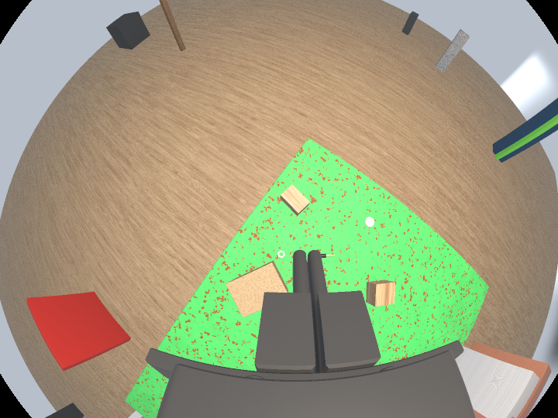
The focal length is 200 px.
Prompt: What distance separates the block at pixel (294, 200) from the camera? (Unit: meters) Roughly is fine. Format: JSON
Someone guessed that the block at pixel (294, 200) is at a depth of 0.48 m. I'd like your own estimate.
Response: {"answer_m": 0.39}

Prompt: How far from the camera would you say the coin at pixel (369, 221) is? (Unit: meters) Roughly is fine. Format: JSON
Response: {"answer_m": 0.41}

